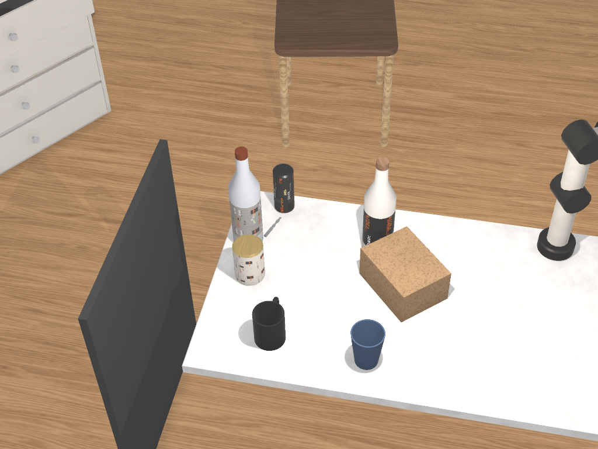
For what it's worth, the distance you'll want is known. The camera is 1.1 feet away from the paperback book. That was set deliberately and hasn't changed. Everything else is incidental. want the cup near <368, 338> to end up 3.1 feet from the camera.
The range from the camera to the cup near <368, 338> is 7 feet.
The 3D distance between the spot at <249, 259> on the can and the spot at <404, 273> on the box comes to 1.2 feet.
